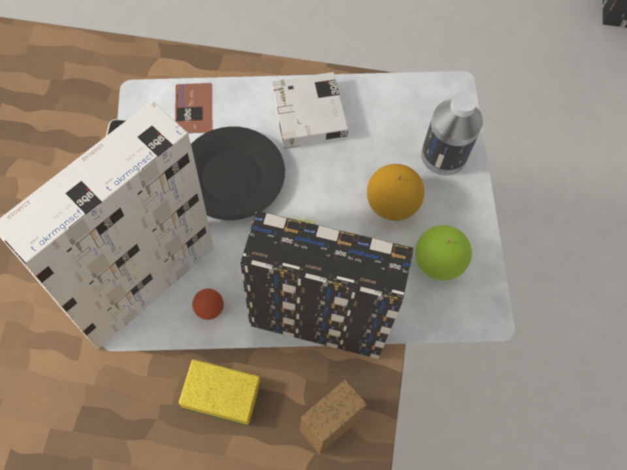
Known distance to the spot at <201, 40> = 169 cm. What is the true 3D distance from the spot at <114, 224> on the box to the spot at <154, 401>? 20 cm.
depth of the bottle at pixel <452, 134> 70 cm.
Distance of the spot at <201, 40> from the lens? 169 cm.
